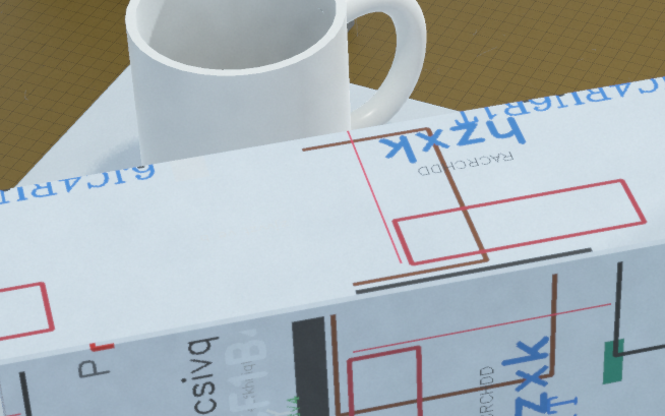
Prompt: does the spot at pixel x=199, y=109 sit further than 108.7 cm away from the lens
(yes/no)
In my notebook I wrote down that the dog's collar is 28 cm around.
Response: No.

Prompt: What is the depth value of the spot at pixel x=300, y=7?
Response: 76.2 cm.

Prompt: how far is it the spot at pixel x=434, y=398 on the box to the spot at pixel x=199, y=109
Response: 20.4 cm.

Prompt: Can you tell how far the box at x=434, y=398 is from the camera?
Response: 53.7 cm.

